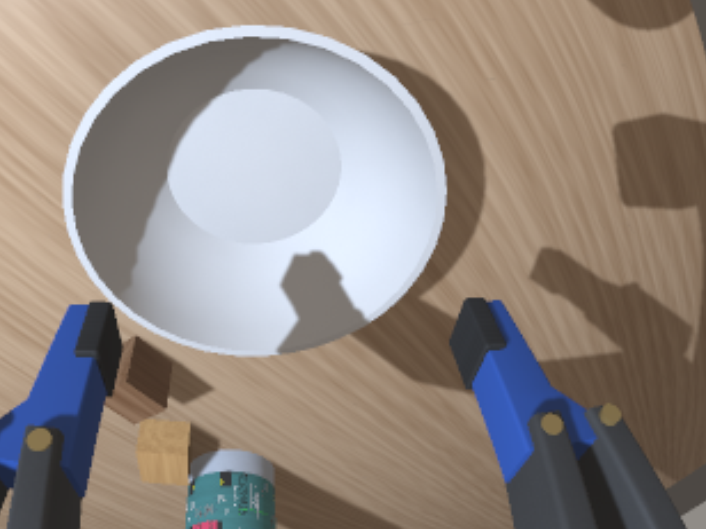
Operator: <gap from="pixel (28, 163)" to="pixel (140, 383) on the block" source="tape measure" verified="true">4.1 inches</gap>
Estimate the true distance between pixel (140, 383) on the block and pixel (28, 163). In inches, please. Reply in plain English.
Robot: Measured point to point, pixel (140, 383) on the block and pixel (28, 163) are 4.1 inches apart.
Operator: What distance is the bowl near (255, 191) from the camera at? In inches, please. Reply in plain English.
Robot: Seen from the camera, the bowl near (255, 191) lies at a depth of 6.9 inches.
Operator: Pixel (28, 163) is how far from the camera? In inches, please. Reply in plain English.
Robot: Pixel (28, 163) has a depth from the camera of 6.1 inches.
